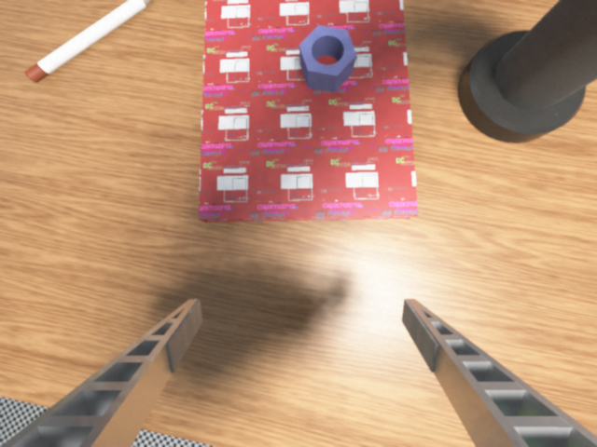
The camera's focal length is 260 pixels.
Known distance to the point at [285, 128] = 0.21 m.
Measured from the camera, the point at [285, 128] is 0.21 m away.
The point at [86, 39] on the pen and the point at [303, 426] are 0.372 m apart.
